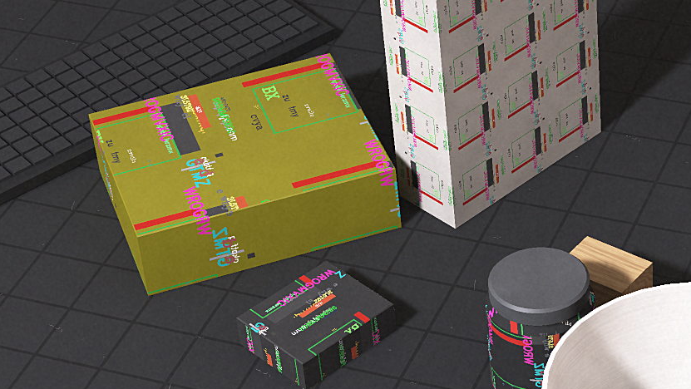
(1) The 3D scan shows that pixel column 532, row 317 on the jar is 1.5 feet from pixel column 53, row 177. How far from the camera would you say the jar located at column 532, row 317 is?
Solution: 4.8 feet
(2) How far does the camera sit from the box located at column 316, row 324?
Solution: 5.1 feet
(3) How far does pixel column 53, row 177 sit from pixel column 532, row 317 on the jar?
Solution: 1.5 feet
